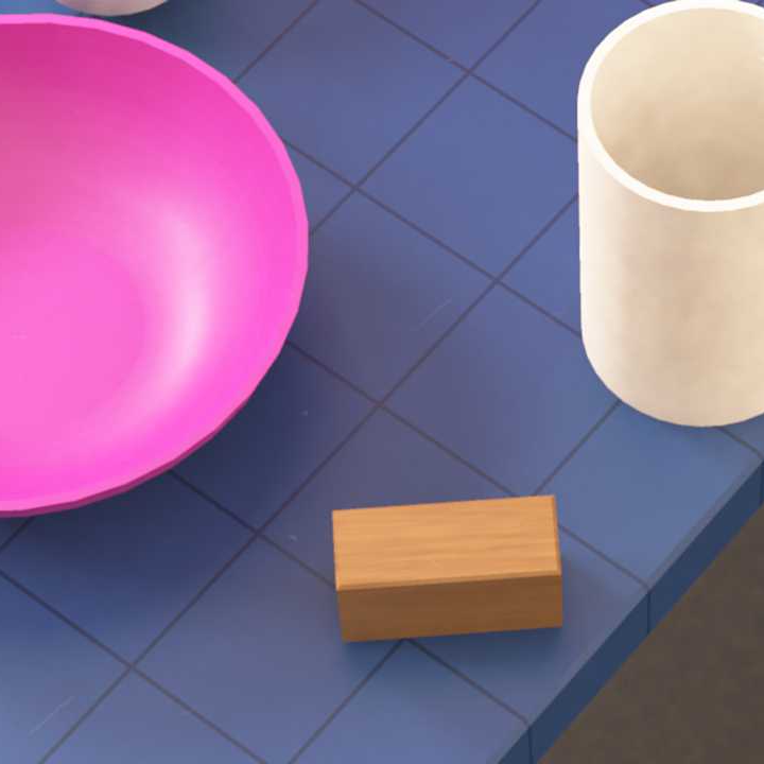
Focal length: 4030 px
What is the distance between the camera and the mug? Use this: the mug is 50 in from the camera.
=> 50 in
